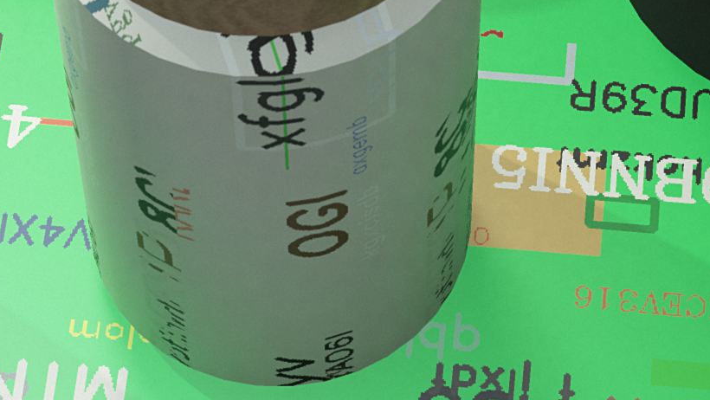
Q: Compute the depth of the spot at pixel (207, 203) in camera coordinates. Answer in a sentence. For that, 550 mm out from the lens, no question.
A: It's 550 mm away.
